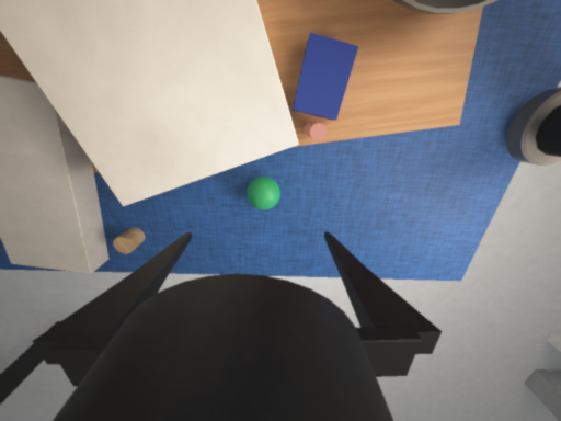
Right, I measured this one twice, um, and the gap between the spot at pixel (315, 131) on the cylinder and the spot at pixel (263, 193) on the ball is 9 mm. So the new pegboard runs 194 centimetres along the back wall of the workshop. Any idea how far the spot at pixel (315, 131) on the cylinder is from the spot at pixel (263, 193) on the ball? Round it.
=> 9 mm can't be right. It looks like about 9 centimetres.
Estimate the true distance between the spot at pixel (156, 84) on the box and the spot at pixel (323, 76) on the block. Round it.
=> Roughly 16 centimetres.
